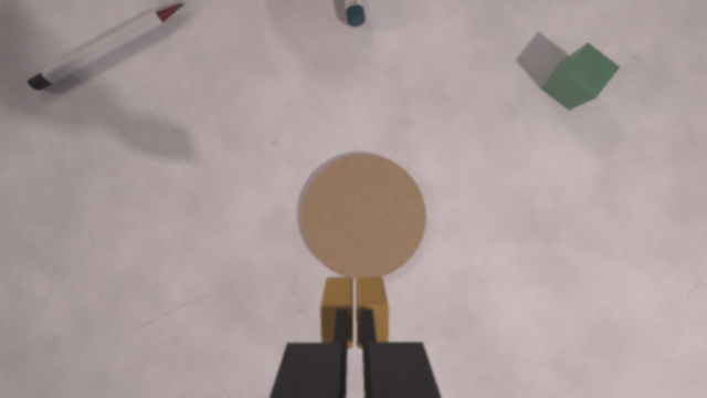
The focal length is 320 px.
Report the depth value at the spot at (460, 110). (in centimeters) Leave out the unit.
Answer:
24.4
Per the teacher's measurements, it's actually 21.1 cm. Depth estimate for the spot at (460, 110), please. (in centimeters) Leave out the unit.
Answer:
21.1
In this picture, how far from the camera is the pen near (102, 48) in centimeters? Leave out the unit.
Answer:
20.4
